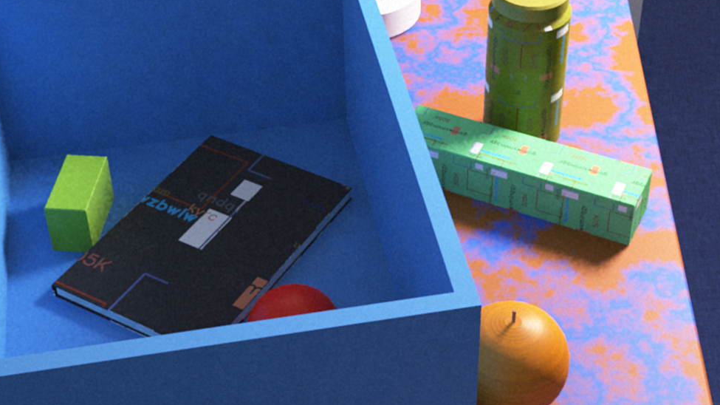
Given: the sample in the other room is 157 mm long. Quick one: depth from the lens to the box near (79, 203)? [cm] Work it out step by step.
Actual size ≈ 7.5 cm
Edges: (61, 250), (96, 157)
Size in pixels = sqrt((96 - 61)^2 + (250 - 157)^2) = 99 px
Focal length ≈ 1360 px
Depth = focal length * actual size / size in pixels = 1360 * 7.5 / 99 = 103.0 cm
